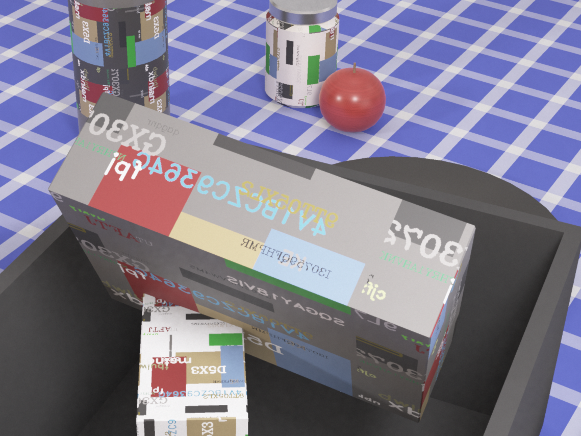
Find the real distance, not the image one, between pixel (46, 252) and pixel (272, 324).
The distance is about 155 mm.
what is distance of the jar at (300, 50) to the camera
1137 mm, roughly.
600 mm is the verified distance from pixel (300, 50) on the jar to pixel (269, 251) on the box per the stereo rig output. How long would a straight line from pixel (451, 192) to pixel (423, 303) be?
It comes to 509 mm.
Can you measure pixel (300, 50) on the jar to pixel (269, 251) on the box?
600 mm
